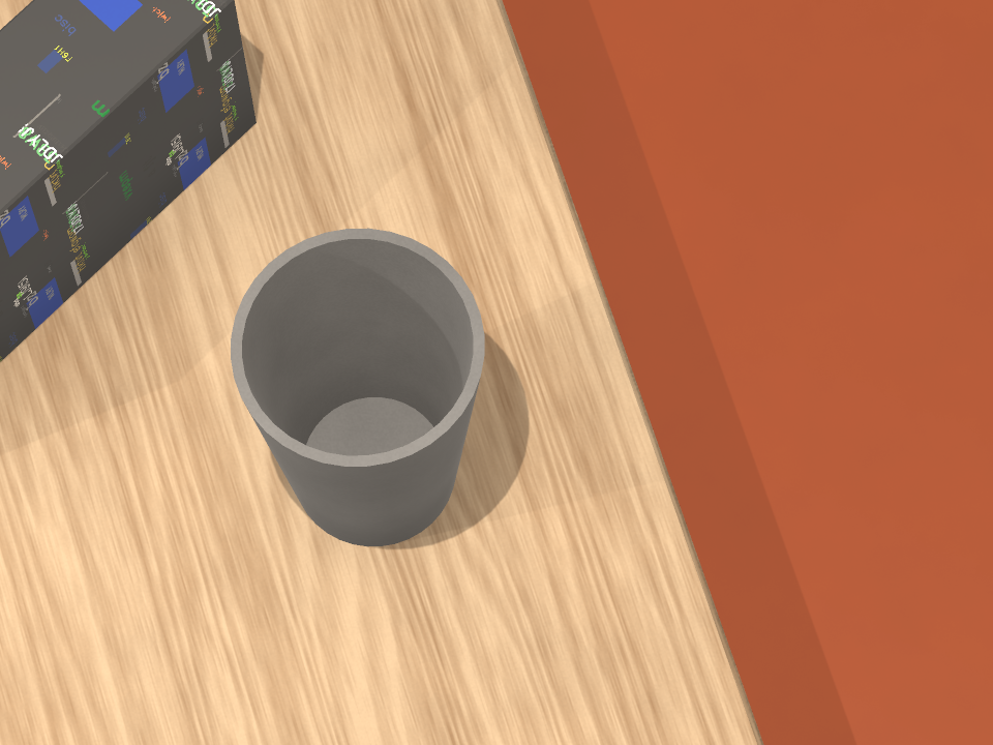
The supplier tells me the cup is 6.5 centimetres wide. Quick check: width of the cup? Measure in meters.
0.065 meters
